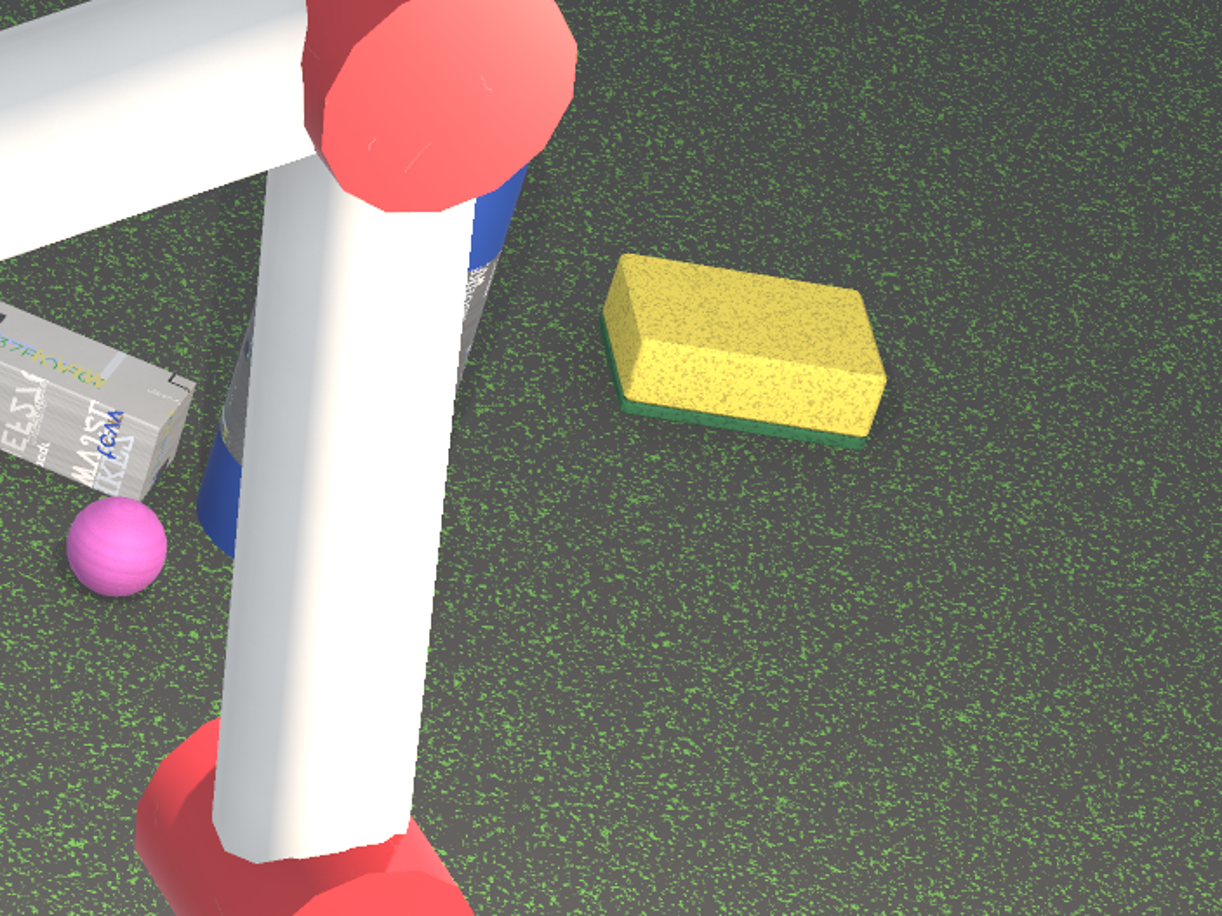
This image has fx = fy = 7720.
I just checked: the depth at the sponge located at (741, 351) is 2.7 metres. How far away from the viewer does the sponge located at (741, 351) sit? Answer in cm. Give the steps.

Depth = 270.0 cm (given)
There's nothing to calculate: the depth is 270.0 cm.
